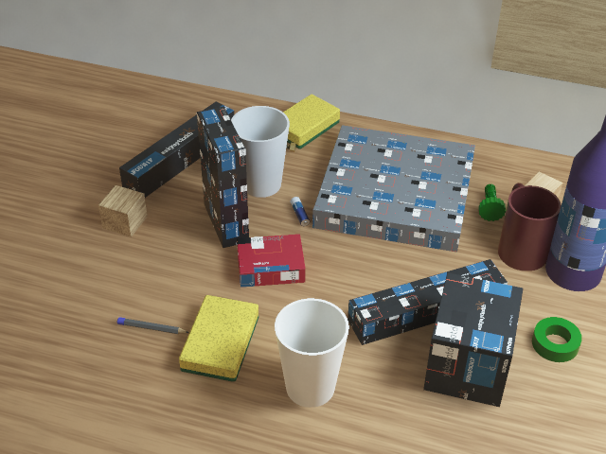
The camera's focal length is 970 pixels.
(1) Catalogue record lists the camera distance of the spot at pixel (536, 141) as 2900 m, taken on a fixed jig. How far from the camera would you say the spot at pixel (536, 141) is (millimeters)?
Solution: I think there's been a mix-up: it looks like 2859 millimeters, not 2900 m.
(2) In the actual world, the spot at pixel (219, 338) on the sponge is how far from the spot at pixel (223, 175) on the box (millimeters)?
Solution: My estimate is 214 millimeters.
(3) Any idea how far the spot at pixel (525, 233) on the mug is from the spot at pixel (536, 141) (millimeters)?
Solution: I'd say 1649 millimeters.
